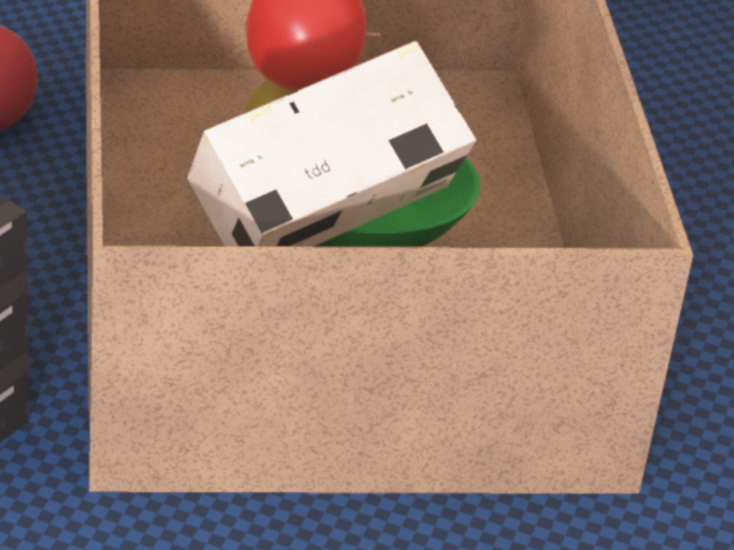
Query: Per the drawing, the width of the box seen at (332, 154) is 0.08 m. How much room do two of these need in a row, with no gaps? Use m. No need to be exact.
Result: 0.16 m
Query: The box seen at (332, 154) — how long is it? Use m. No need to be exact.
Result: roughly 0.14 m
